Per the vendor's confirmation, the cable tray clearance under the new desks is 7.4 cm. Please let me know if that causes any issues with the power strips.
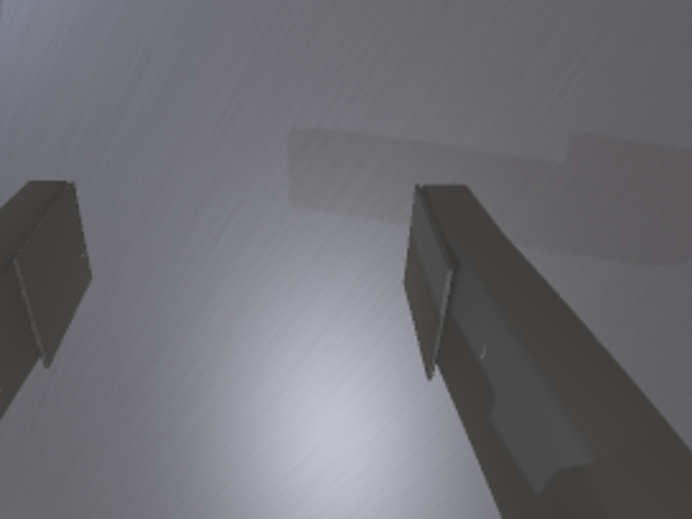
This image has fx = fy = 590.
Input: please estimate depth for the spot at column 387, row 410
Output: About 21.5 cm
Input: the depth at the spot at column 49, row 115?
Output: About 14 cm
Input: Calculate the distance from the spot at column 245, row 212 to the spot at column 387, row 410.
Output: About 9.8 cm
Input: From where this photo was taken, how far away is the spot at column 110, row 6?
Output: About 12.5 cm
